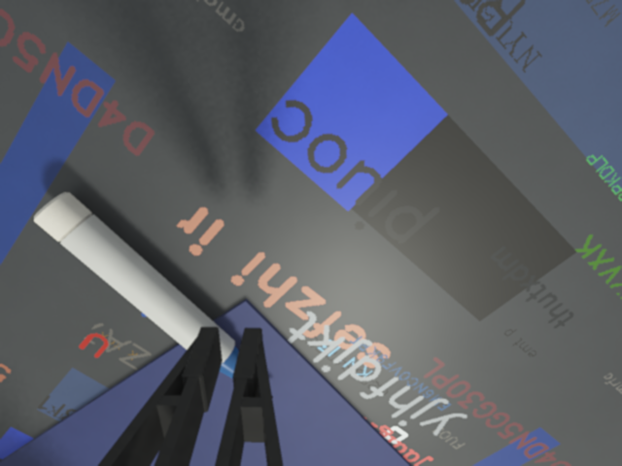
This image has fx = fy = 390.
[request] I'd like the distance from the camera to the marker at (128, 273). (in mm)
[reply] Approximately 152 mm.
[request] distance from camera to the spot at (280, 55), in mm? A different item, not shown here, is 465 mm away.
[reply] Approximately 131 mm.
